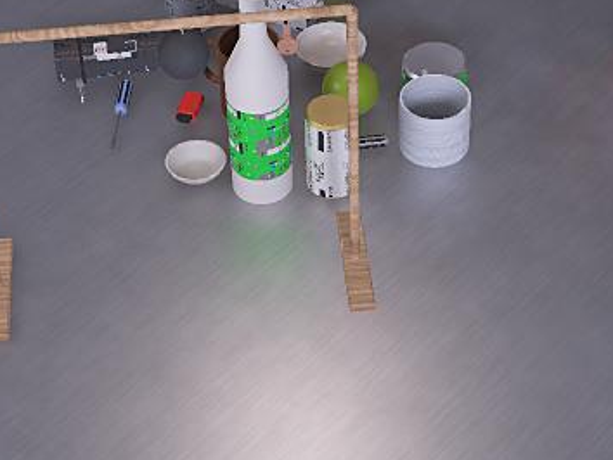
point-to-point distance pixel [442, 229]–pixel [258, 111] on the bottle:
0.3 m
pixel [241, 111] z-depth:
2.1 m
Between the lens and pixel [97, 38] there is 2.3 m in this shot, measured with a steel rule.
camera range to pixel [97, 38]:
2.3 m
